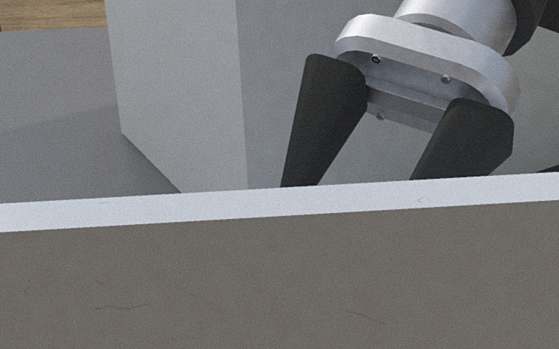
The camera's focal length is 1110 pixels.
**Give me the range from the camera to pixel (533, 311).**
0.41 m.

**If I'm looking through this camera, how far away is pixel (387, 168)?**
0.829 m.

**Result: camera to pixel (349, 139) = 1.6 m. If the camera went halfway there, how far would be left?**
0.8 m.

